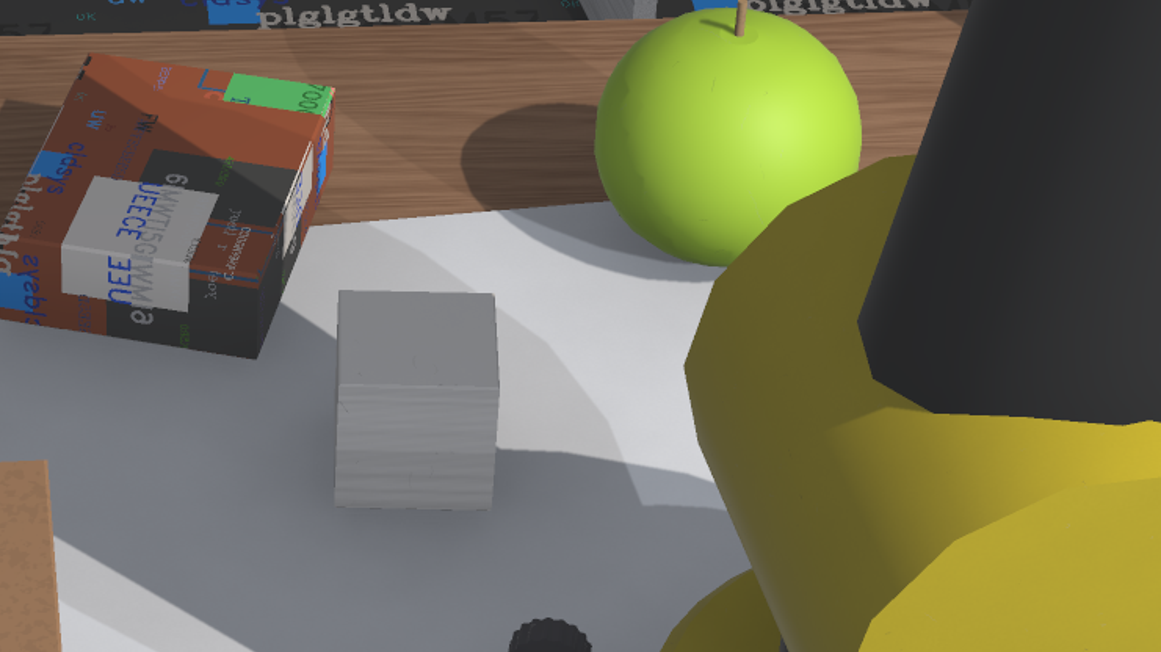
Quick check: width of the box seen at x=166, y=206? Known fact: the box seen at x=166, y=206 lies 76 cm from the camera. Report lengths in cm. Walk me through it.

Depth = 76.0 cm (from the question)
Edge pixels: (25, 181), (308, 226)
Size in pixels = sqrt((308 - 25)**2 + (226 - 181)**2) = 287 px
Focal length ~ 3840 px
Actual size = depth * size in pixels / focal length = 76.0 * 287 / 3840 = 5.7 cm
